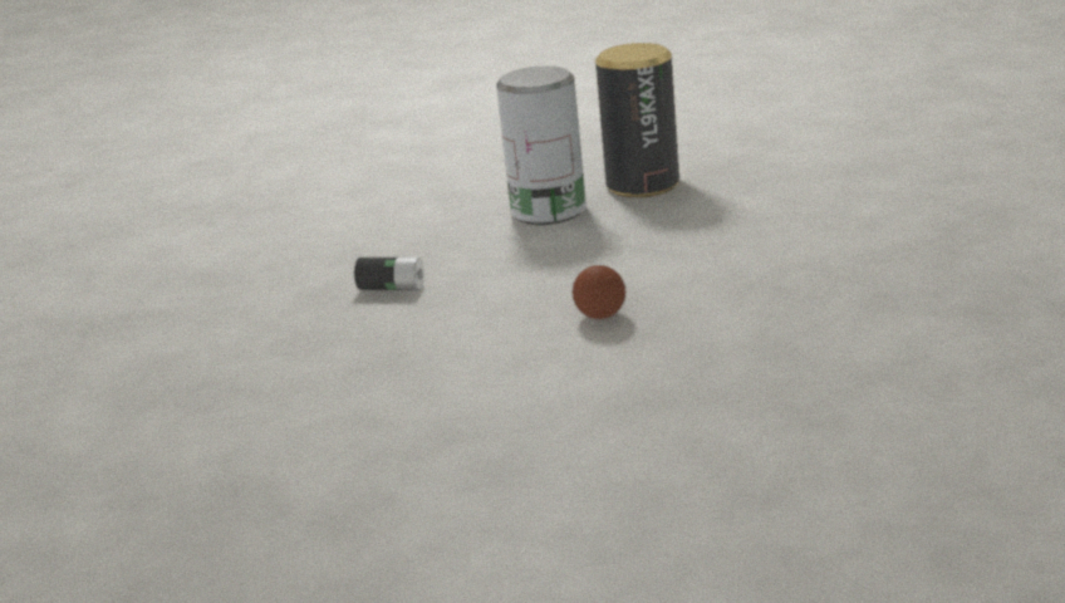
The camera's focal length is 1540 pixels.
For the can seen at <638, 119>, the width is 64mm.
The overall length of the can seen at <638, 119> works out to 132mm.
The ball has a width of 39mm.
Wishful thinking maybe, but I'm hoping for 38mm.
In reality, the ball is 39mm wide.
